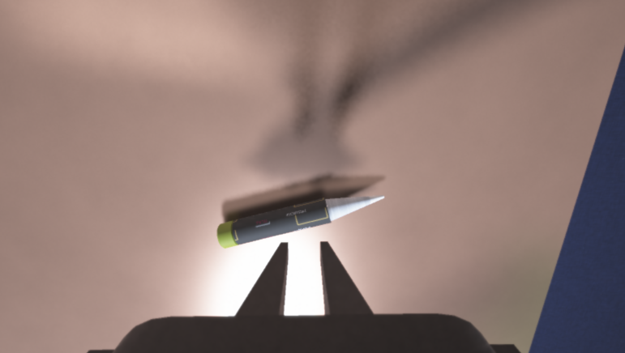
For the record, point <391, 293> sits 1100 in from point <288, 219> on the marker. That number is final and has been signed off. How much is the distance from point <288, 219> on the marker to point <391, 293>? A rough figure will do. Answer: 1100 in can't be right. It looks like about 4 in.
